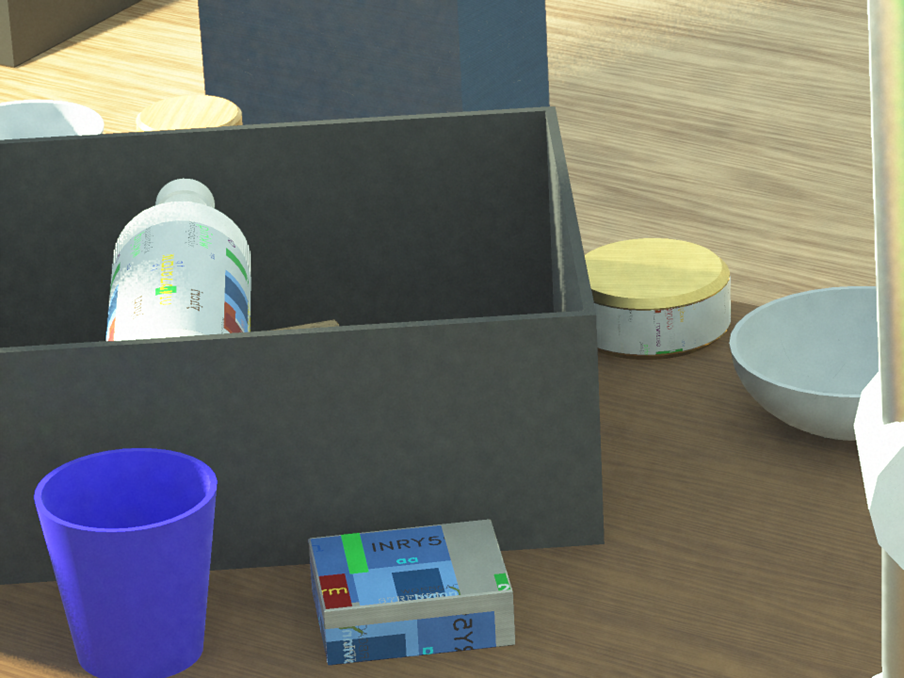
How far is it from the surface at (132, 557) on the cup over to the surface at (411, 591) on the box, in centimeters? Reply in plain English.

About 13 cm, straight-line.

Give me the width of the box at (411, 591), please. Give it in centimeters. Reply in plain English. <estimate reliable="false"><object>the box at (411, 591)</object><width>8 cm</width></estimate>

Something like 9 cm.

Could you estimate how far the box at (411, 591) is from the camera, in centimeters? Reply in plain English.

It's roughly 184 cm from the lens.

